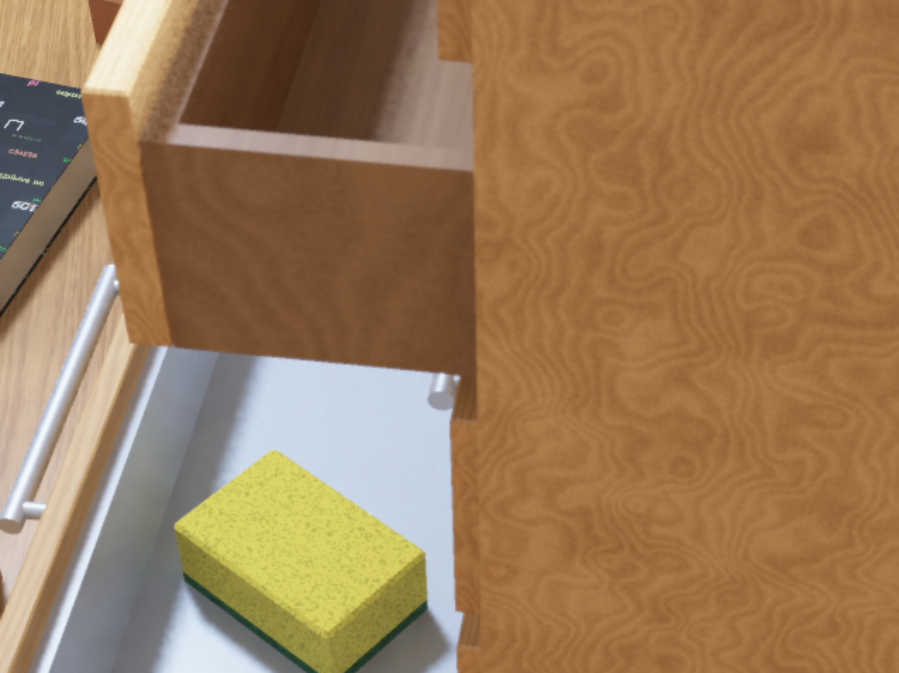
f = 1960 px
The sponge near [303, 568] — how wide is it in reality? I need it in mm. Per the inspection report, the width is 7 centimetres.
70 millimeters
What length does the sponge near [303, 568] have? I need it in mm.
101 millimeters
